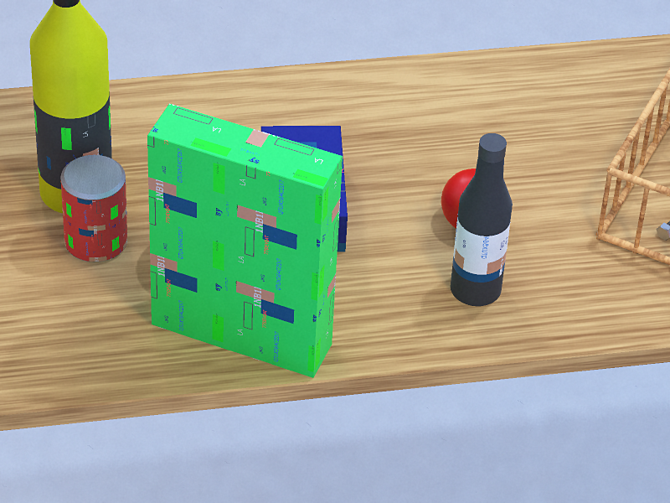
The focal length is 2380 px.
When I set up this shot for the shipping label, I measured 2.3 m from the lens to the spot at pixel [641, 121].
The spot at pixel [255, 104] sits 2.44 m from the camera.
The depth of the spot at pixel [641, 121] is 2.3 m.
